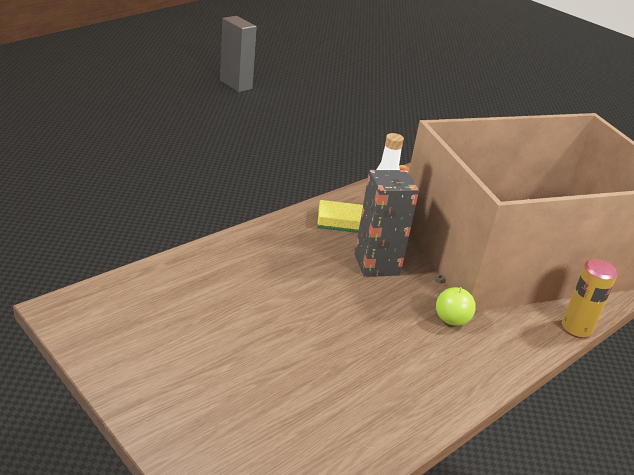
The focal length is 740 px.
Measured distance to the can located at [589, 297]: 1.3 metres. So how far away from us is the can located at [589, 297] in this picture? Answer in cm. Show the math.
Distance from the camera = 130.0 cm (given)
No estimate is needed, so the answer is 130.0 cm.
